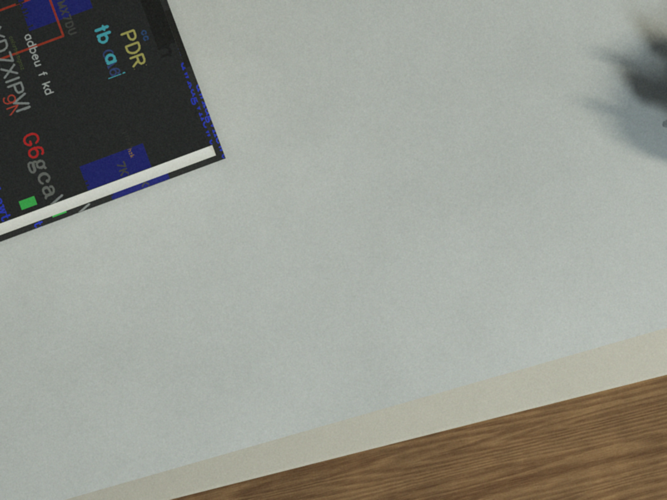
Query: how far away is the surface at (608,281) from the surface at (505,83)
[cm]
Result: ~5.6 cm
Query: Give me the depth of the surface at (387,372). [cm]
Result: ~35.2 cm
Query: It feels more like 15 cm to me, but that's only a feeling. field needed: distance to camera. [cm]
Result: ~35.2 cm
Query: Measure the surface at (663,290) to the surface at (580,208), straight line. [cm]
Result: ~2.9 cm
